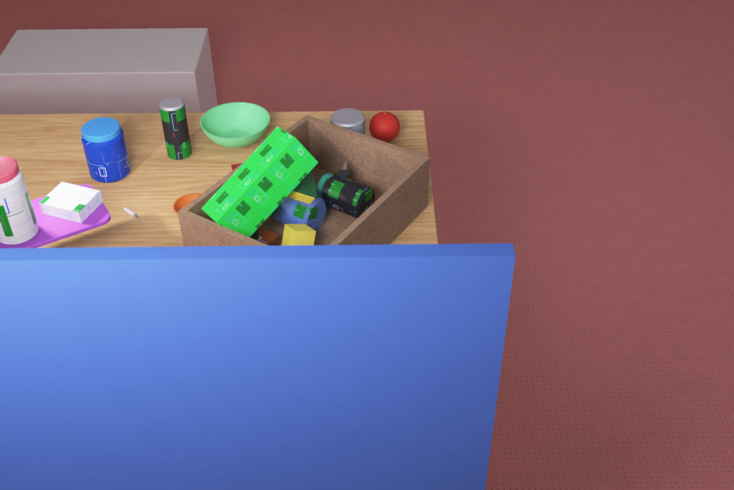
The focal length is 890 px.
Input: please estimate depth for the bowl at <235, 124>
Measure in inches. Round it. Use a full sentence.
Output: Along the camera's viewing axis, the bowl at <235, 124> is 82 in out.
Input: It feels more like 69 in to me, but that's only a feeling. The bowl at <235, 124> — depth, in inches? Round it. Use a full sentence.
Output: The depth of the bowl at <235, 124> is 82 in.
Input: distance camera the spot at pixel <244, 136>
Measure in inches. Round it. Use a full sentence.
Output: Relative to the camera, the spot at pixel <244, 136> sits at a depth of 77 in.
